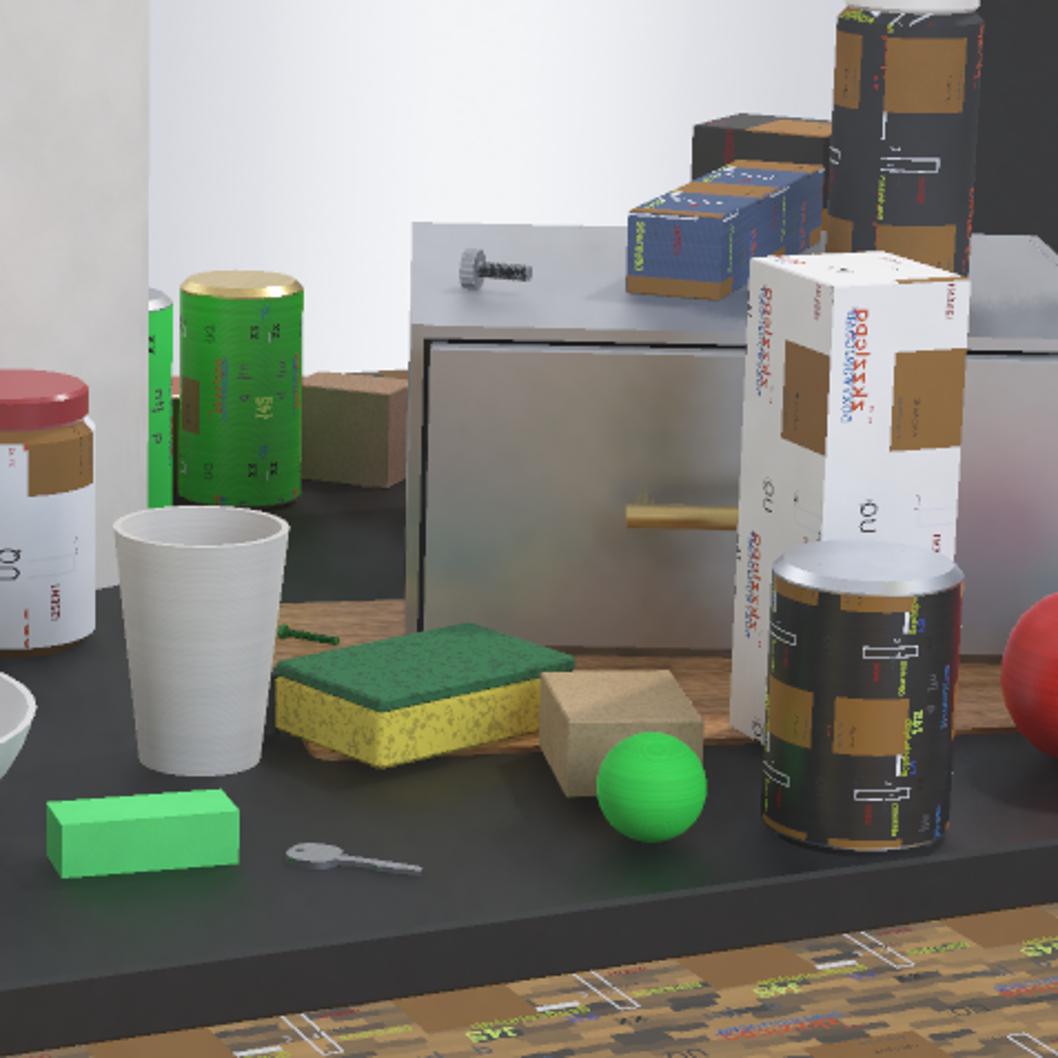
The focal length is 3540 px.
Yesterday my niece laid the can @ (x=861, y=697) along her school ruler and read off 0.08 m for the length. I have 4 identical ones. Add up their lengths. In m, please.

0.32 m

